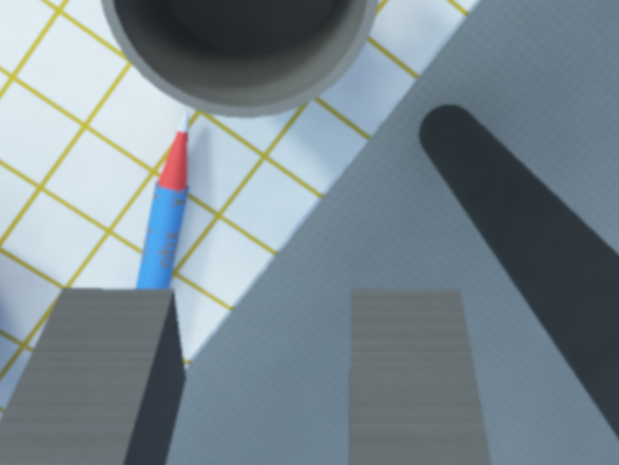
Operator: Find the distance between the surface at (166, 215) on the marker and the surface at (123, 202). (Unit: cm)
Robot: Measured point to point, the surface at (166, 215) on the marker and the surface at (123, 202) are 2.2 centimetres apart.
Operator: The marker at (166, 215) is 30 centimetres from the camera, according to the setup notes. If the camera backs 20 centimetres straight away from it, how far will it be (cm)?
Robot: Going by the figure you gave, it's 50 centimetres.
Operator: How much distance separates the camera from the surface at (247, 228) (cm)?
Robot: In camera coordinates, the surface at (247, 228) has a depth of 31.6 centimetres.
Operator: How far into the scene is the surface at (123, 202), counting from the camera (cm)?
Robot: The z-distance from the camera to the surface at (123, 202) is 31 centimetres.
